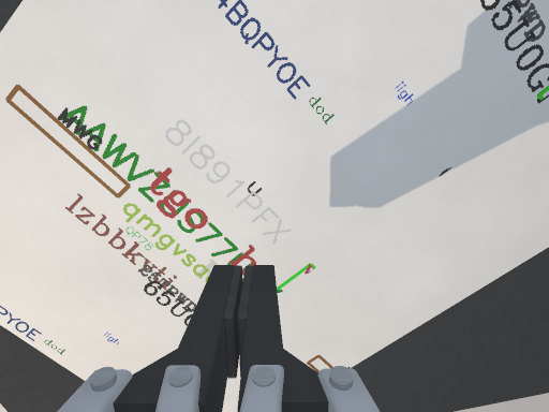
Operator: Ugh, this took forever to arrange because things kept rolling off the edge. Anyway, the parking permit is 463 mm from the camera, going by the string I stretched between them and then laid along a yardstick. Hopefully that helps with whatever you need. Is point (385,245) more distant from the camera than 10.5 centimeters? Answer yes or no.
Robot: yes
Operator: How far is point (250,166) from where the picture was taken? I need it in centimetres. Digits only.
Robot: 13.4
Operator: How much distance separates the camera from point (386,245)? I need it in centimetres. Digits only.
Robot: 14.6
